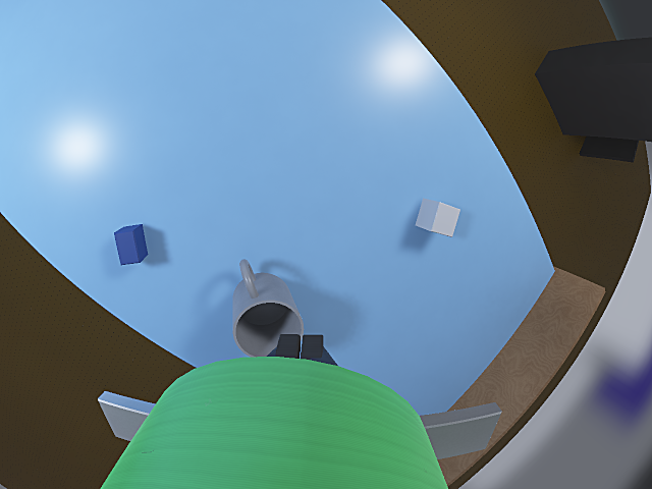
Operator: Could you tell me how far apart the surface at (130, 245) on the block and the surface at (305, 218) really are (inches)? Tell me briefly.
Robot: Approximately 8.7 inches.
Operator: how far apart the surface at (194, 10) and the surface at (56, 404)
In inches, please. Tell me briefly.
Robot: Roughly 87.2 inches in a straight line.
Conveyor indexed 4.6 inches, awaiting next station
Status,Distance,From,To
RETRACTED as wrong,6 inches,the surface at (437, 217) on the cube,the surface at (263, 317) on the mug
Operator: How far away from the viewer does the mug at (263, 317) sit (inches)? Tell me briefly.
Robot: Its depth is about 15.6 inches.
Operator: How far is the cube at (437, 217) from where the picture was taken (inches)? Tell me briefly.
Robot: Roughly 15.4 inches from the viewpoint.
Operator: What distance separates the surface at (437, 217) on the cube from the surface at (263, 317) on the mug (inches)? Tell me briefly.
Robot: Close to 11 inches.
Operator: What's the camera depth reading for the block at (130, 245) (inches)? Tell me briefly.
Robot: Estimated at 11.4 inches.
